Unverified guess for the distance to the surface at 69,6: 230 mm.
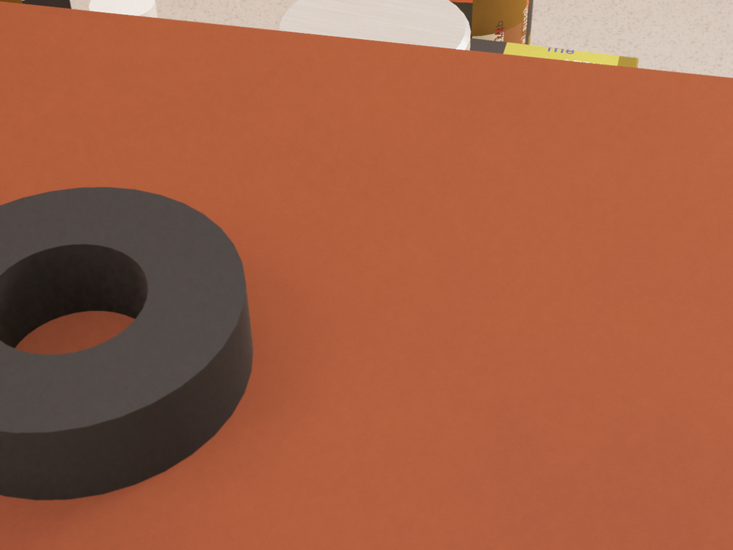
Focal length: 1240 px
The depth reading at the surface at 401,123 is 319 mm.
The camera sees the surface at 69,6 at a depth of 580 mm.
